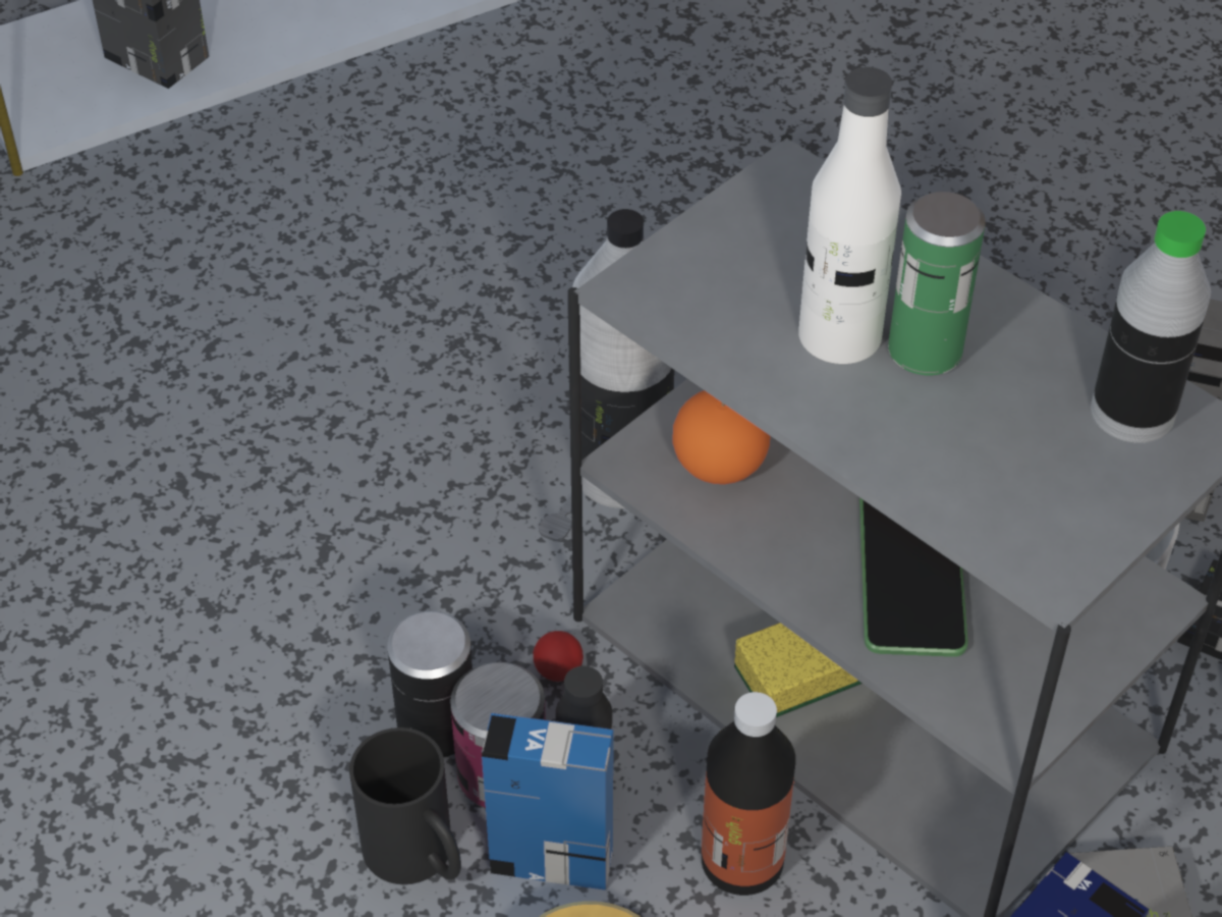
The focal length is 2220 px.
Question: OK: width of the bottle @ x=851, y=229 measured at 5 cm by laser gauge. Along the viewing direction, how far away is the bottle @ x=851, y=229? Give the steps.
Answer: Real size ≈ 5.0 cm (as stated)
Endpoints: (811, 209), (897, 220)
Apparent size = √((897 − 811)² + (220 − 209)²) = 87 px
Depth = focal length × real size ÷ apparent size = 2220 × 5.0 ÷ 87 = 127.6 cm
